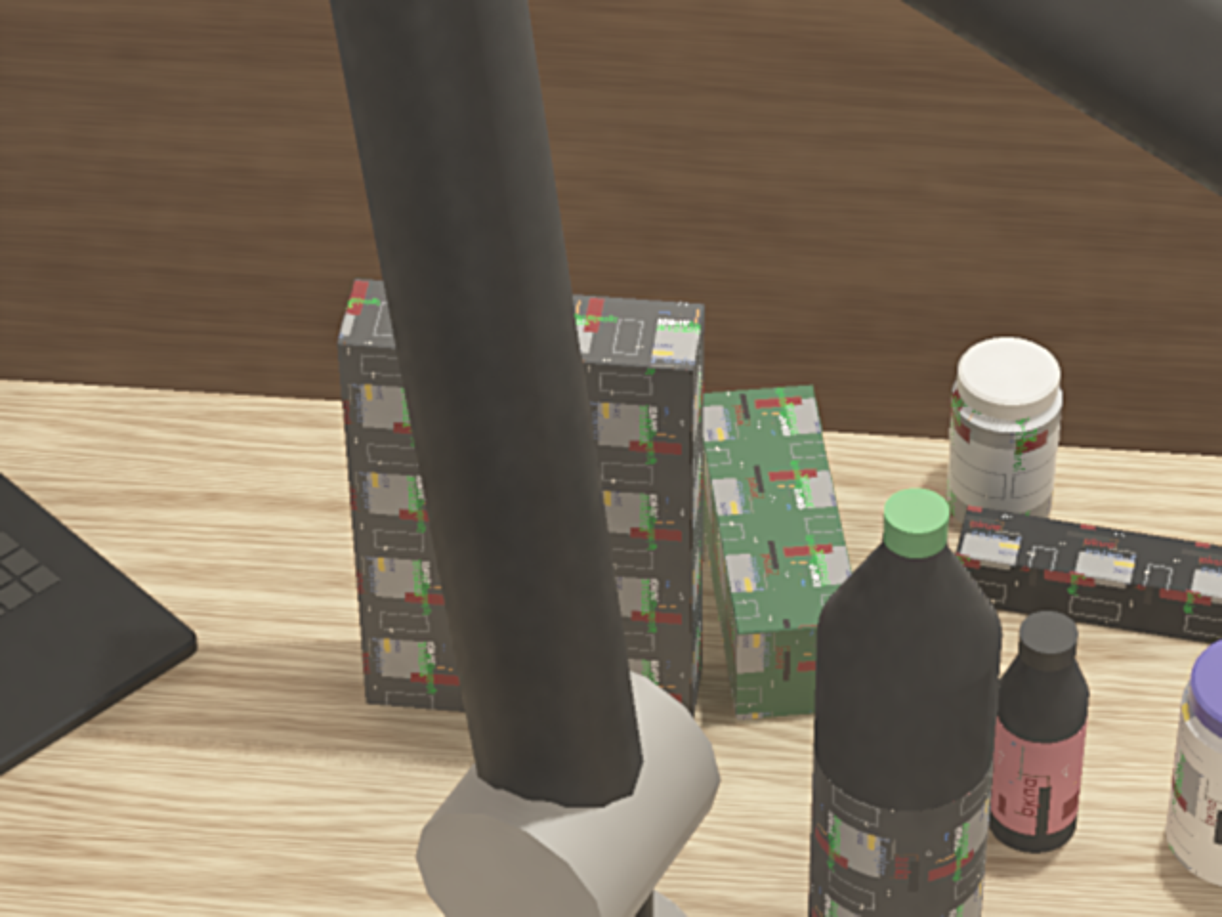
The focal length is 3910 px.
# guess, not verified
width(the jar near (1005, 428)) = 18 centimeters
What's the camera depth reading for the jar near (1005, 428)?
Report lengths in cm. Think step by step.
Actual span ≈ 6.0 cm
Edges: (952, 428), (1059, 435)
Span in pixels = √((1059 - 952)² + (435 - 428)²) = 107 px
Depth = focal length · actual span / span in pixels = 3910 · 6.0 / 107 = 219.3 cm
